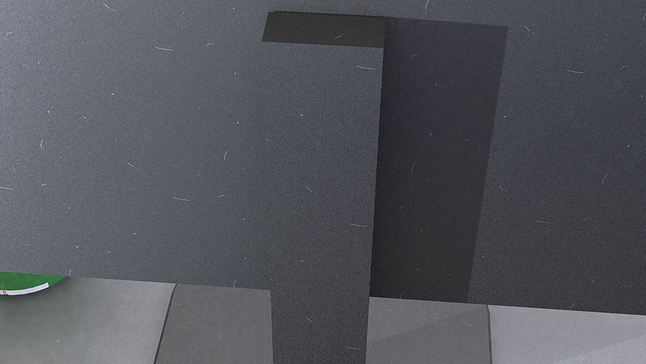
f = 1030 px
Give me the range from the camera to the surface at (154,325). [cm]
The surface at (154,325) sits about 70.2 centimetres away.
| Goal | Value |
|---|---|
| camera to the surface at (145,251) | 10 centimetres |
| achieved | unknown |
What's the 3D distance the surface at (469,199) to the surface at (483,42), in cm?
10 centimetres
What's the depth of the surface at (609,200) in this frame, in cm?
Its depth is about 54.2 centimetres.
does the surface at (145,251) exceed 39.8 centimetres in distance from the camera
Yep.
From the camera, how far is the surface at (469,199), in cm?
Approximately 55 centimetres.
